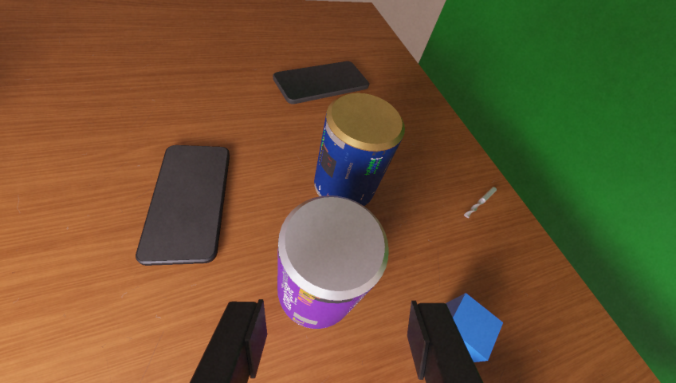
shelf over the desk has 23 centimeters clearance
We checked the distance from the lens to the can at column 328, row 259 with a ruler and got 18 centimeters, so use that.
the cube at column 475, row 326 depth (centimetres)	25
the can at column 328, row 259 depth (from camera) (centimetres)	18
